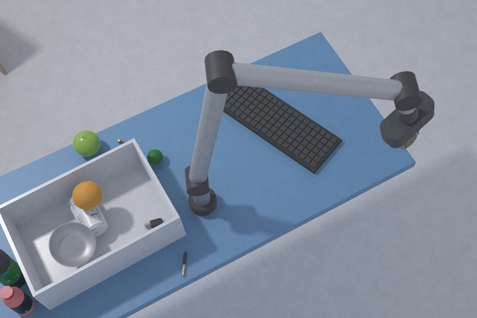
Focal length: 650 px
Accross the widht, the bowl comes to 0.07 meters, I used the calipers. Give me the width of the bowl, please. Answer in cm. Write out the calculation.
True size: about 7.0 cm, as given
There's nothing to calculate: the width is 7.0 cm.
